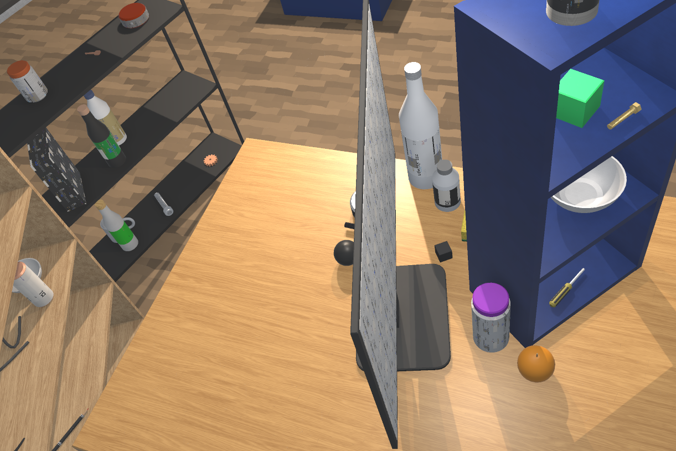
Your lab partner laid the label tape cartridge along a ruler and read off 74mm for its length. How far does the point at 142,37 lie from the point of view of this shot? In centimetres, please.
196
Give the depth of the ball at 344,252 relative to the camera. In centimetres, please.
129.6
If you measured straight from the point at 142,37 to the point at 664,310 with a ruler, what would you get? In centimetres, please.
156.8
